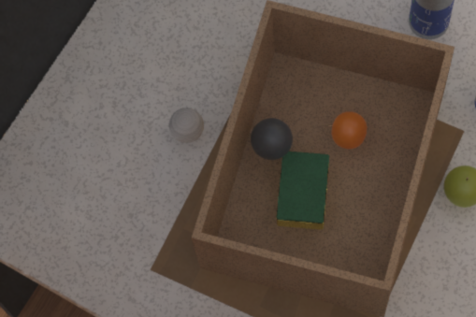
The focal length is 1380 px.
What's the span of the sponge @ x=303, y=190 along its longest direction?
It's 0.12 meters long.
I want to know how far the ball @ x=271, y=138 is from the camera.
Looks like 2.15 meters.
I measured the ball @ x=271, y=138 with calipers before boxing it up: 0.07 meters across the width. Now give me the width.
0.07 meters wide.
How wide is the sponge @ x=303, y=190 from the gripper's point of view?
0.08 meters
